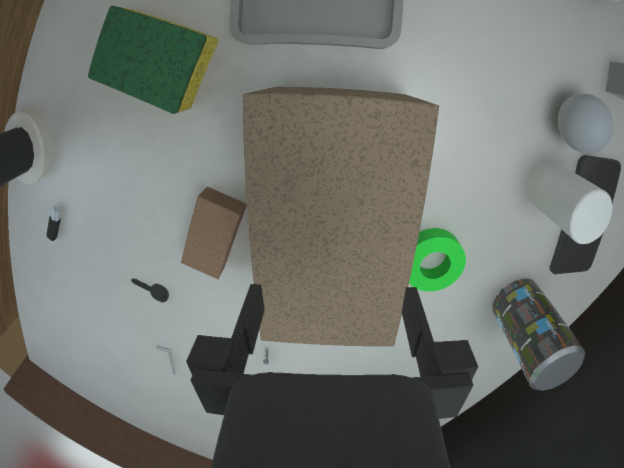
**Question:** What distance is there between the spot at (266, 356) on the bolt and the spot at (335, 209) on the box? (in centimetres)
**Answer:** 27.8

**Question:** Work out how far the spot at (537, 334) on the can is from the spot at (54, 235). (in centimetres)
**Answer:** 56.7

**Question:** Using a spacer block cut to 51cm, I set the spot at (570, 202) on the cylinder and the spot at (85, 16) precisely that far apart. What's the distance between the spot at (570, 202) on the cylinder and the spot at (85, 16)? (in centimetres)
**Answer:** 51

